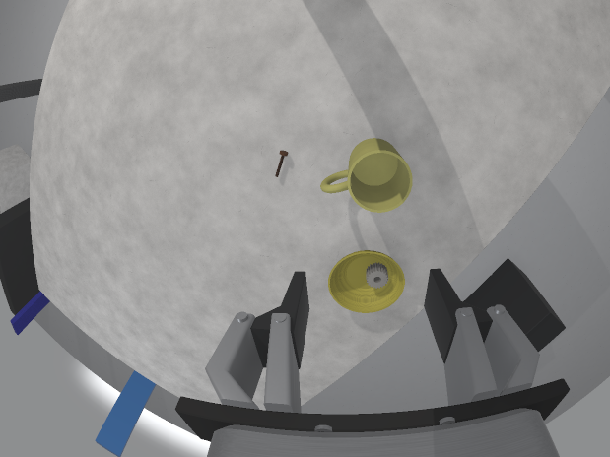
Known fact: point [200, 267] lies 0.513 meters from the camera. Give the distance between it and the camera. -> The depth is 0.513 meters.
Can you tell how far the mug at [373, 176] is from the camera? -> The camera is 0.386 meters from the mug at [373, 176].
